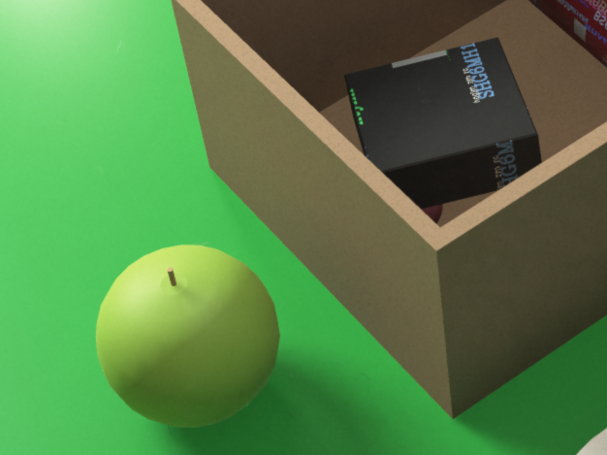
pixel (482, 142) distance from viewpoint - 33.2 inches
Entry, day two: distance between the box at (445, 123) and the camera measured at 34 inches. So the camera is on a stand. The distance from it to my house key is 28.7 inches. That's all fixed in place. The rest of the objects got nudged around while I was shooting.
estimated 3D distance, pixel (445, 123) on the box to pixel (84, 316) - 7.8 inches
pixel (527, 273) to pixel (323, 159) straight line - 4 inches
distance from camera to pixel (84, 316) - 35.8 inches
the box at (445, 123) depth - 34 inches
